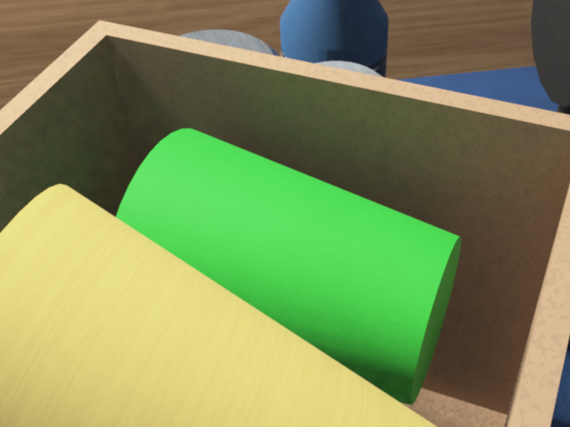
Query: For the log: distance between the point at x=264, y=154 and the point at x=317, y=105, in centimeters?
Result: roughly 3.9 cm
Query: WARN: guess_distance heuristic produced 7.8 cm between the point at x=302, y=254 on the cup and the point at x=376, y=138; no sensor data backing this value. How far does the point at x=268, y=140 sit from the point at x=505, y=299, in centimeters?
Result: roughly 11.6 cm
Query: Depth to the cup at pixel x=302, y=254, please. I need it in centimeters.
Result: roughly 24.8 cm
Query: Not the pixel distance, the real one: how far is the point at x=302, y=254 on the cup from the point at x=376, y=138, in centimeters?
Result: roughly 7.3 cm
